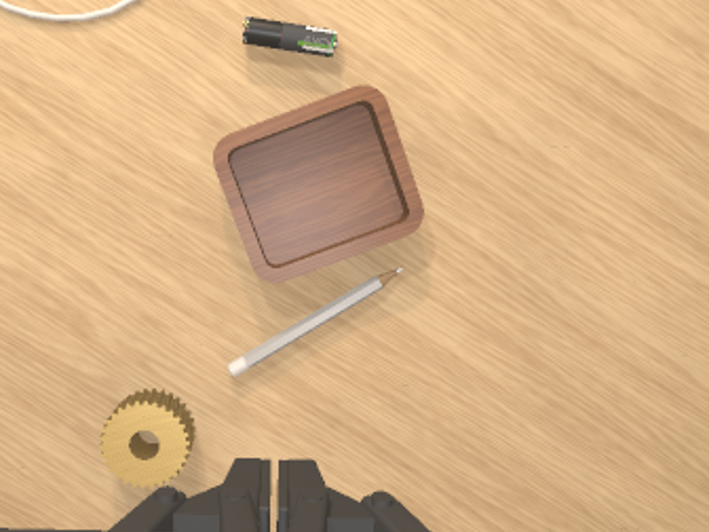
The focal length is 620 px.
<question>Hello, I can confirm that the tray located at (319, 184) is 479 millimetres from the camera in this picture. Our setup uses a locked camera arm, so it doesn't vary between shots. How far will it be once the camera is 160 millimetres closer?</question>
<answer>319 millimetres.</answer>
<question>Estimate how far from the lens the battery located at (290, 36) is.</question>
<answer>449 millimetres.</answer>
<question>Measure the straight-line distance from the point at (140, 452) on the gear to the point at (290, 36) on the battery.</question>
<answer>336 millimetres.</answer>
